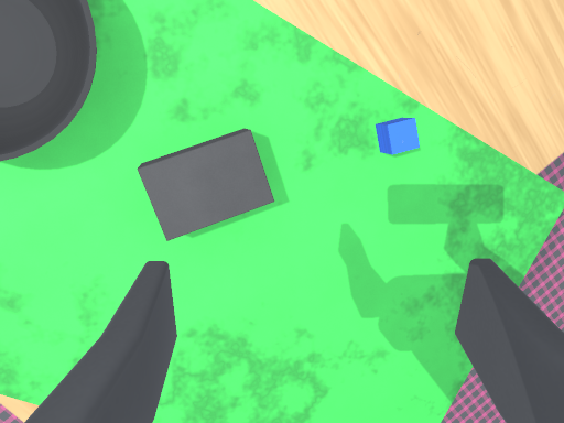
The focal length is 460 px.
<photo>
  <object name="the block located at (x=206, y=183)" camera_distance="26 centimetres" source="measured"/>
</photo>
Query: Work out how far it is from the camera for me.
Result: 26 centimetres.
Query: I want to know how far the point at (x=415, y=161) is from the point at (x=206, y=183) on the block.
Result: Around 15 centimetres.
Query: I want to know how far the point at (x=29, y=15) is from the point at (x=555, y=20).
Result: Around 34 centimetres.
